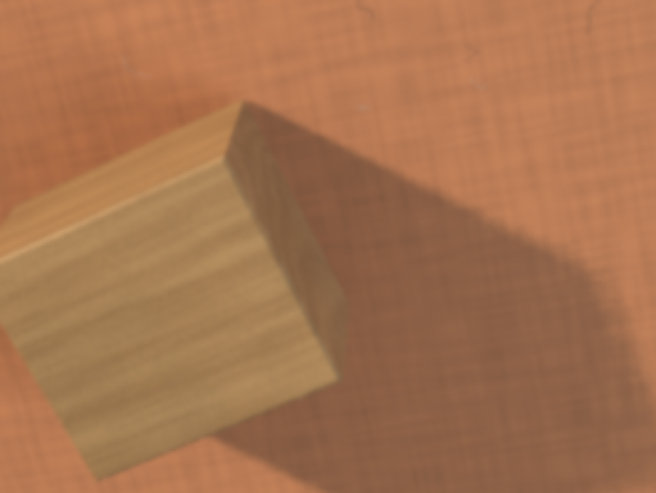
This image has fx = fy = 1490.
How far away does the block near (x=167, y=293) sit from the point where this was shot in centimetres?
23.4 centimeters
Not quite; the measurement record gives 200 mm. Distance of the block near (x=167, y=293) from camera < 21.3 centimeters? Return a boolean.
True
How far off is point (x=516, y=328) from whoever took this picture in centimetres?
23.1 centimeters
